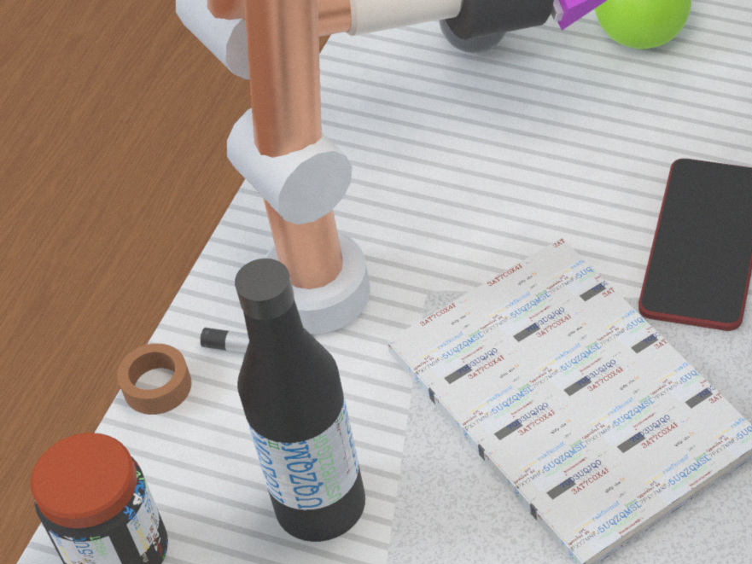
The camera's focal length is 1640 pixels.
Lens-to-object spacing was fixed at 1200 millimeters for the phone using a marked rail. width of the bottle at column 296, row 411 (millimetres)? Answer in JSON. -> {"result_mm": 58}
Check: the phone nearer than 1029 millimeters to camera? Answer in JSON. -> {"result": false}
